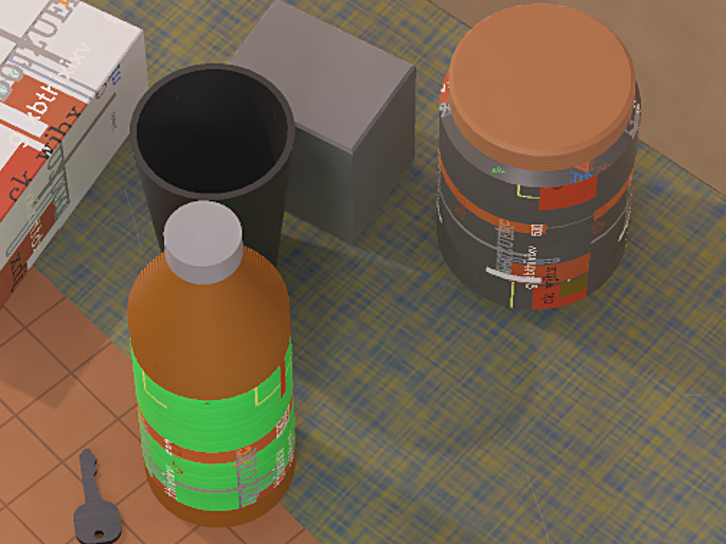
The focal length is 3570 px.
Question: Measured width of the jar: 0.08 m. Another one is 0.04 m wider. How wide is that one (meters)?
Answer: 0.12

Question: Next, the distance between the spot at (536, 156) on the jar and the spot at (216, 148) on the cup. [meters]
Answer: 0.15

